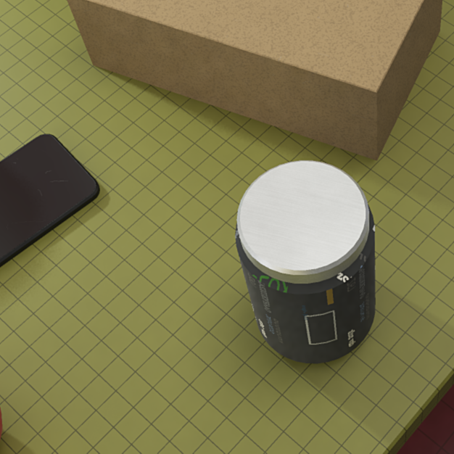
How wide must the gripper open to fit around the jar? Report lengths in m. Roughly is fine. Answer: 0.08
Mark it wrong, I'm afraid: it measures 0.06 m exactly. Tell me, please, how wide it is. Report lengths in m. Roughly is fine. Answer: 0.06
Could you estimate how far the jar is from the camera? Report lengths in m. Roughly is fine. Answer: 0.4
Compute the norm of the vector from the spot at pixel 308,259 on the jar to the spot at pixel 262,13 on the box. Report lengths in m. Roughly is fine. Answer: 0.18
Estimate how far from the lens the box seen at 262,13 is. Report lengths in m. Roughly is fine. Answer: 0.53
